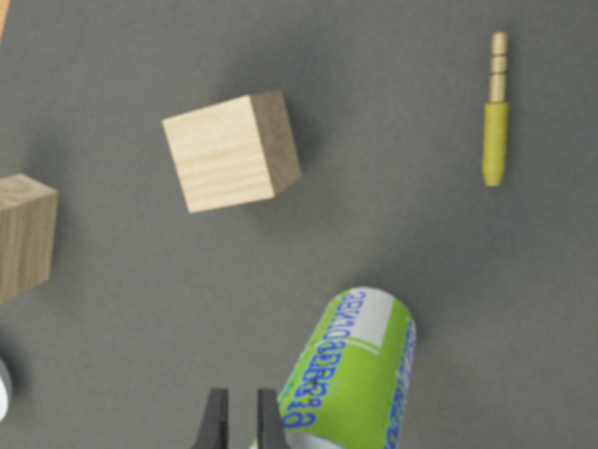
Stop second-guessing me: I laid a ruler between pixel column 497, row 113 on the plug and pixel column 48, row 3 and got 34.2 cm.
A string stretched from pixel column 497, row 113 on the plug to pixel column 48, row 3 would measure 34.2 cm.
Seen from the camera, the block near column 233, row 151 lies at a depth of 30.6 cm.
